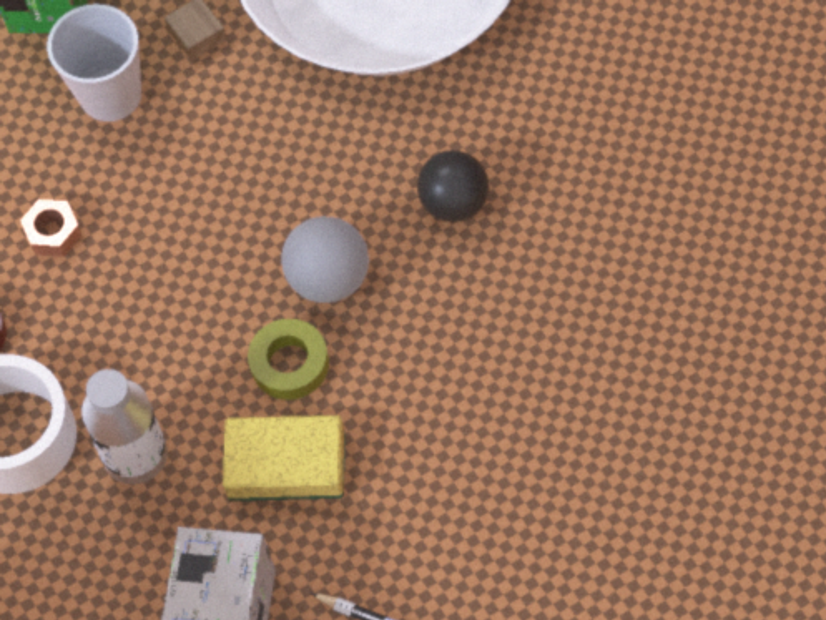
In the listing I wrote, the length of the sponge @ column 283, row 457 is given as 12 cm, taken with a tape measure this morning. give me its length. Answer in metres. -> 0.12m.
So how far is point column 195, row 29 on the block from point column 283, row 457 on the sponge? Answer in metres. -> Around 0.53m.
